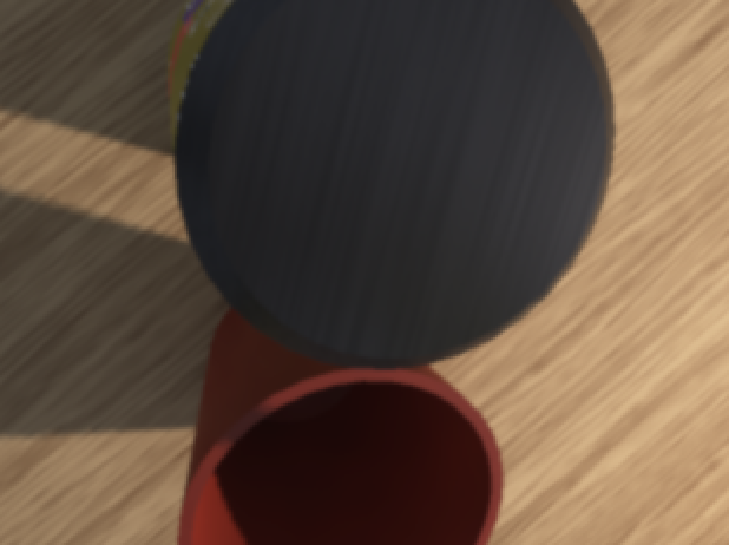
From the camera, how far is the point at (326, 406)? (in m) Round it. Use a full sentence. Relative to the camera, the point at (326, 406) sits at a depth of 0.25 m.
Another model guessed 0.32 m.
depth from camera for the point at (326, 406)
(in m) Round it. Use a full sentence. The camera sees the point at (326, 406) at a depth of 0.25 m.
